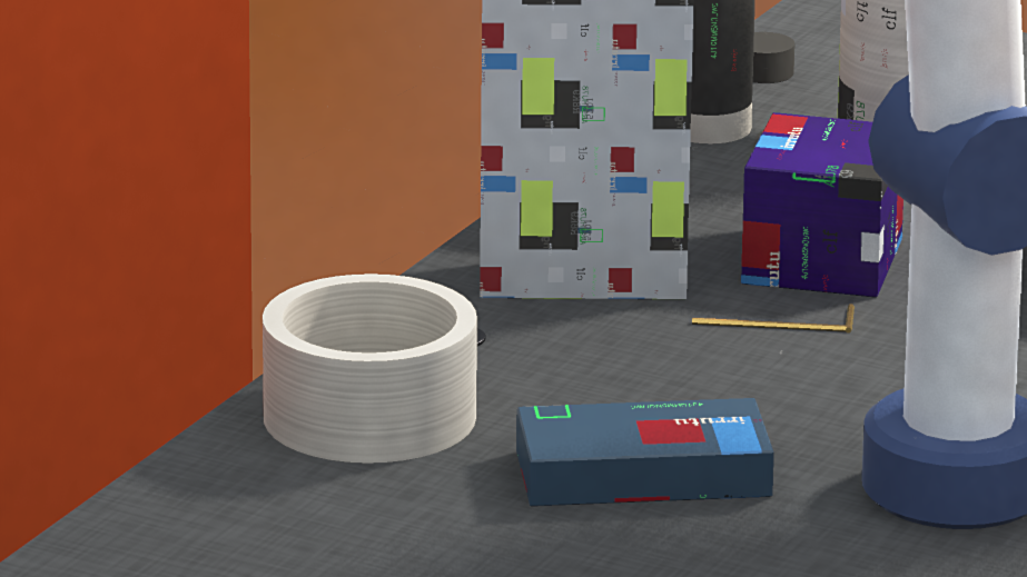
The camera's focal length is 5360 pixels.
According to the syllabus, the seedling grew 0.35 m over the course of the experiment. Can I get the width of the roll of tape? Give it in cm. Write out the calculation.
Depth ~ 231.4 cm
Endpoints: (263, 368), (475, 368)
Apparent size = 475 - 263 = 212 px
True size = depth * apparent size / focal length = 231.4 * 212 / 5360 = 9.2 cm
